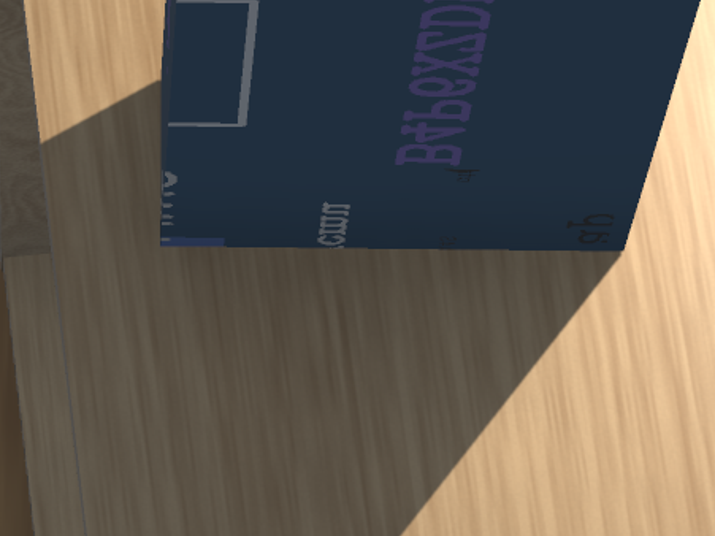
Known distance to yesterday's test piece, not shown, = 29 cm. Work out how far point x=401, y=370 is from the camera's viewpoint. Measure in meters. ~0.964 m
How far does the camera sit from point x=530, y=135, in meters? ~0.919 m
